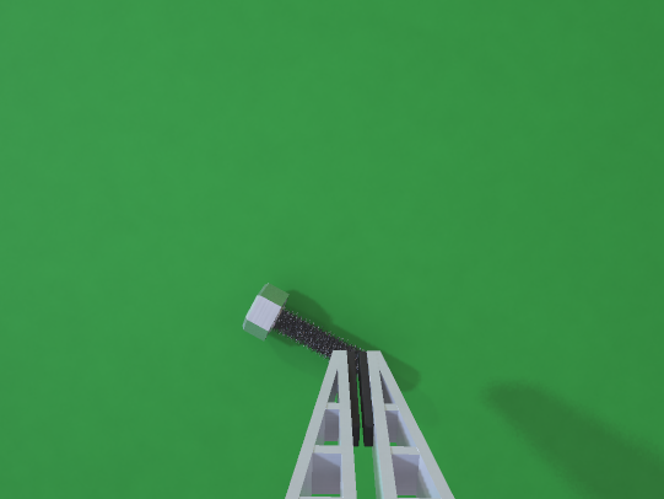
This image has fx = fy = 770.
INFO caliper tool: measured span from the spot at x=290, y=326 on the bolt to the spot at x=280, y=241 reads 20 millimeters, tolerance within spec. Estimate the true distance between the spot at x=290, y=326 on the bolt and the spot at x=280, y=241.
20 millimeters

